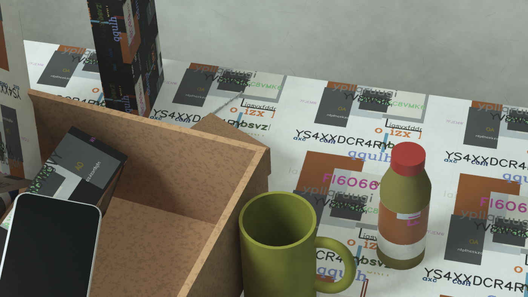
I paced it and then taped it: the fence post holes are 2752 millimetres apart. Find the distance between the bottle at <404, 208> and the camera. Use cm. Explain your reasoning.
Actual size ≈ 4.4 cm
Opposite edges: (379, 203), (429, 207)
Size in the image = sqrt((429 - 379)^2 + (207 - 203)^2) = 50 px
Focal length ≈ 1140 px
Distance = focal length * actual size / size in the image = 1140 * 4.4 / 50 = 100.3 cm
